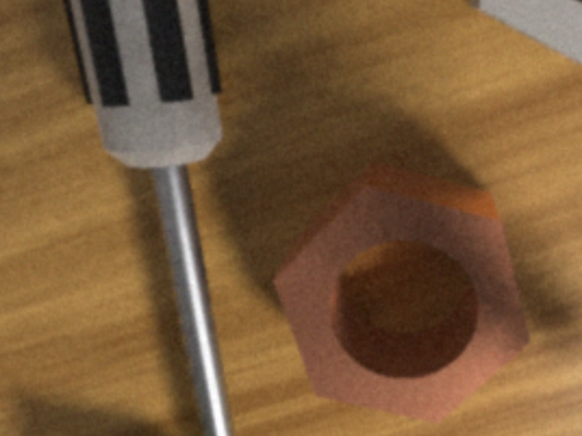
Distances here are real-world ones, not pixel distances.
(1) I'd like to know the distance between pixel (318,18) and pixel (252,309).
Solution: 0.055 m
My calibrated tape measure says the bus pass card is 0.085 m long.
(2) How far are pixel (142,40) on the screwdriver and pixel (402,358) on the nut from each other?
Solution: 0.067 m
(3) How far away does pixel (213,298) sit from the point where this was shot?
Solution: 0.156 m
